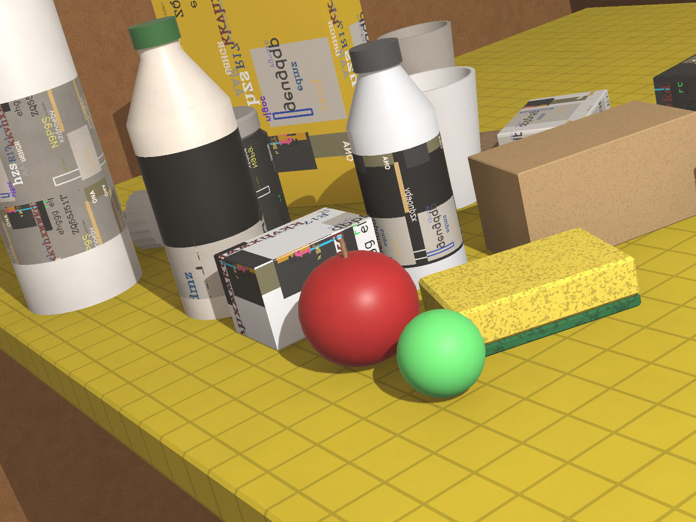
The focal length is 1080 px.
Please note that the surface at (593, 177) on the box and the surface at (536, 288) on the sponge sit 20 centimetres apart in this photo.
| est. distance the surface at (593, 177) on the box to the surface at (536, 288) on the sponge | 20 centimetres |
